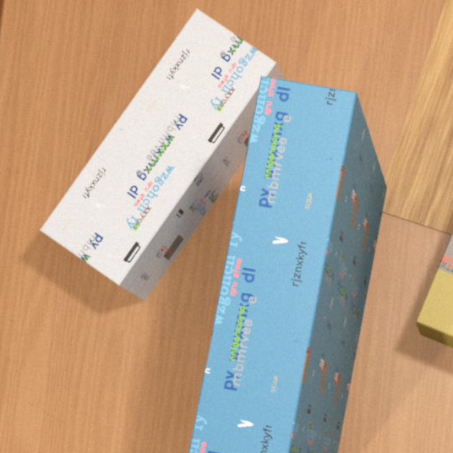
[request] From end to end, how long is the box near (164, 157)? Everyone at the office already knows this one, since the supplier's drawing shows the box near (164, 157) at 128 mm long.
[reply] 128 mm
